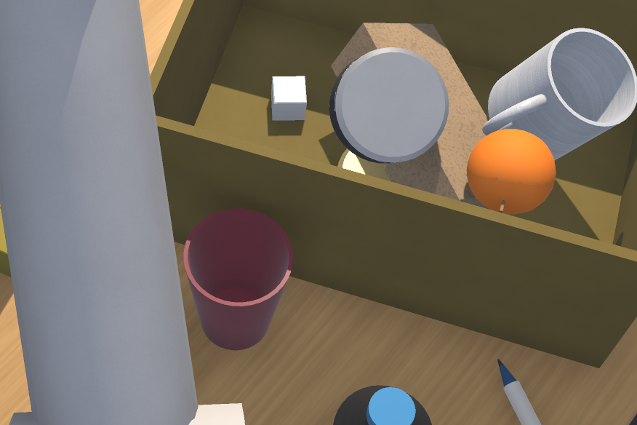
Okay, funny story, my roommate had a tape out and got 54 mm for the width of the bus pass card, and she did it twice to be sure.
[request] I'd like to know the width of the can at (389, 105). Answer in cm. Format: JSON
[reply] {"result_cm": 8.7}
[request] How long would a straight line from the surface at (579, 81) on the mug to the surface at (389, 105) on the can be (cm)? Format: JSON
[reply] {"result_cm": 18.4}
